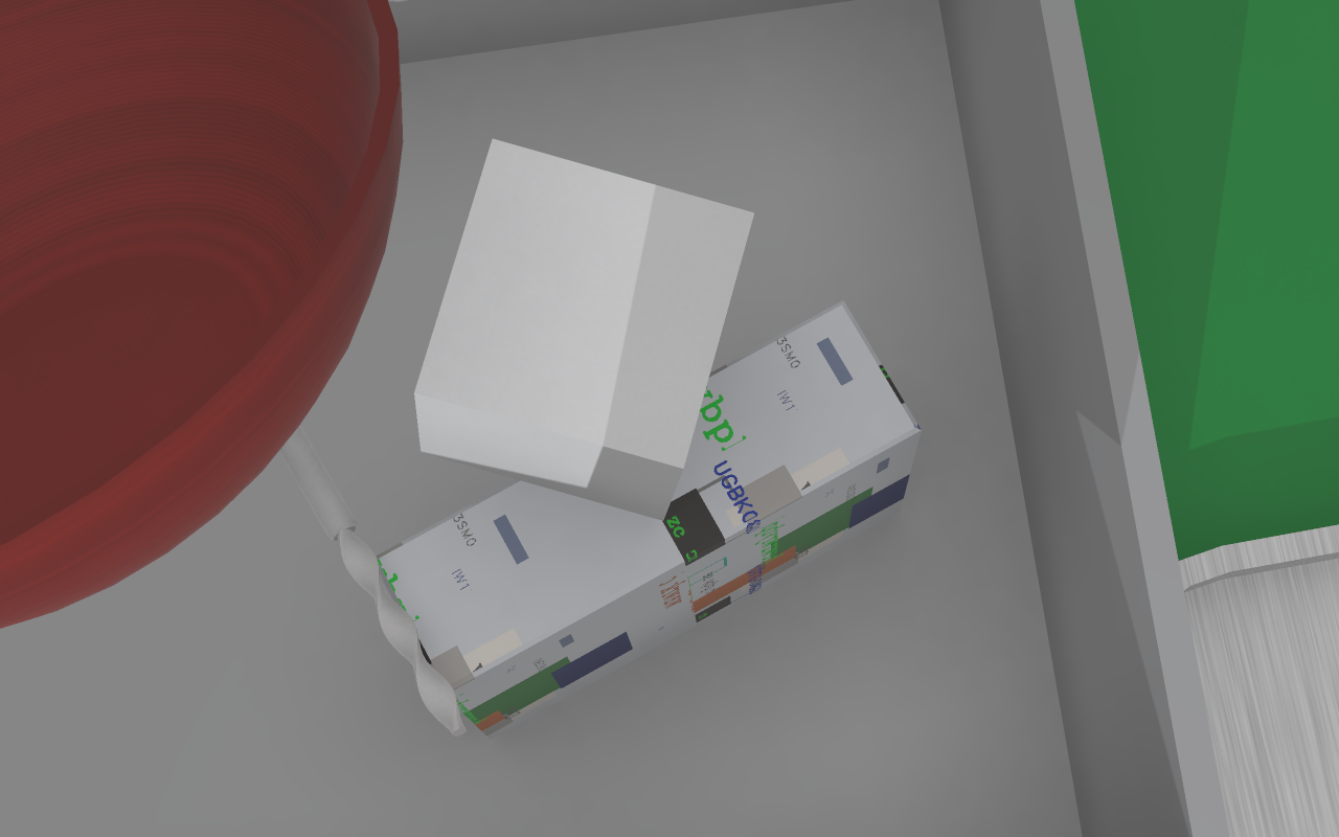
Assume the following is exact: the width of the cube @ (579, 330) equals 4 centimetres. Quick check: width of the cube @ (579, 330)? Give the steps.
Real span: about 4.0 cm (given)
There's nothing to calculate: the width is 4.0 cm.
